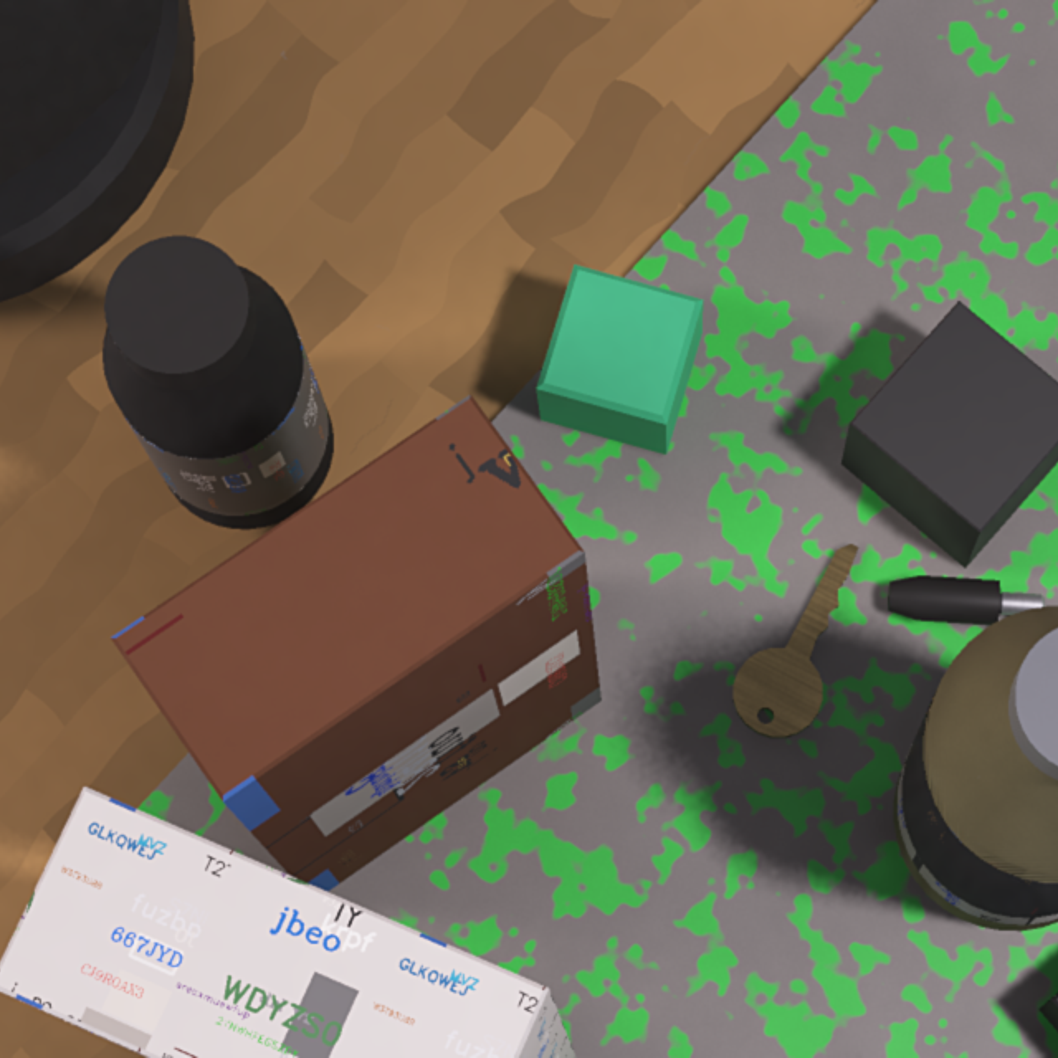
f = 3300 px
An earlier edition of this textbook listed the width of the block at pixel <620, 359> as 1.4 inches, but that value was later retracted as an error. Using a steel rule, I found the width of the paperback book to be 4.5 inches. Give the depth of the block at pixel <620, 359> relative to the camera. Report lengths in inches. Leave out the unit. 30.3
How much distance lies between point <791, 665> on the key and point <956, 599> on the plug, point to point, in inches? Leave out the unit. 1.7
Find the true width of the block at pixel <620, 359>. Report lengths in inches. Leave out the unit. 1.3
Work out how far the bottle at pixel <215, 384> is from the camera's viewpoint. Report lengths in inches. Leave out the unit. 27.5
